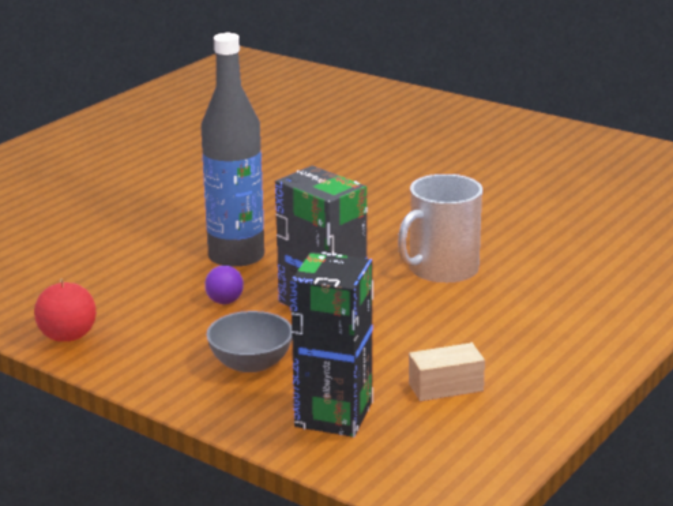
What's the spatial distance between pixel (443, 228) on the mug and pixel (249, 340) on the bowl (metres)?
around 0.29 m
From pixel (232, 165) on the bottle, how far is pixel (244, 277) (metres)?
around 0.15 m
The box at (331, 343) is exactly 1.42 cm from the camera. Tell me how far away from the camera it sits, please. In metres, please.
It looks closer to 1.42 m, so I'd double-check that 1.42 cm.
